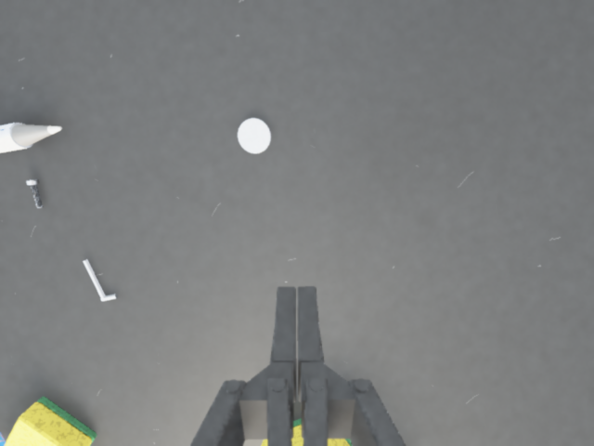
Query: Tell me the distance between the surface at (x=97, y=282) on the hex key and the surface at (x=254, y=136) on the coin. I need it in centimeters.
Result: approx. 18 centimetres
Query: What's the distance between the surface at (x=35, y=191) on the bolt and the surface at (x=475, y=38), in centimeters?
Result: approx. 30.8 centimetres
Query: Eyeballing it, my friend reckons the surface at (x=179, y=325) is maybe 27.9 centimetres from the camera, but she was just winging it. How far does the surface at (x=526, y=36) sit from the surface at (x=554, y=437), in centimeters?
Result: approx. 26.4 centimetres
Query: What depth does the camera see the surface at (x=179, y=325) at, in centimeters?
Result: approx. 28.1 centimetres
